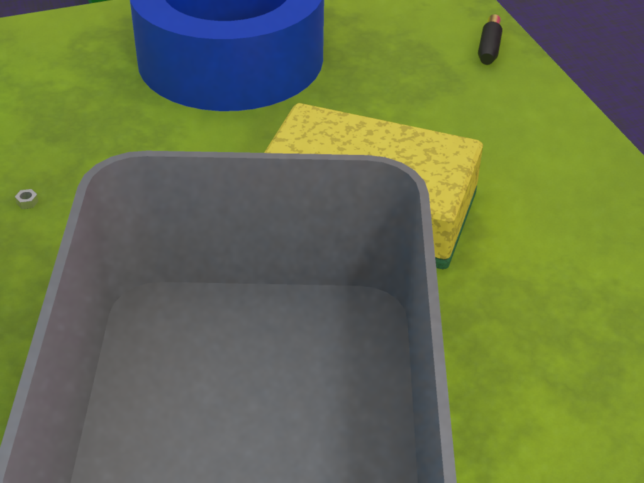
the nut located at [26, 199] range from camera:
54.8 cm
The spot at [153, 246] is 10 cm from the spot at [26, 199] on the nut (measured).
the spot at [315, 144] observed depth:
51.7 cm
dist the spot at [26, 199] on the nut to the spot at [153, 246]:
10 cm
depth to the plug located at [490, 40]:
63.1 cm
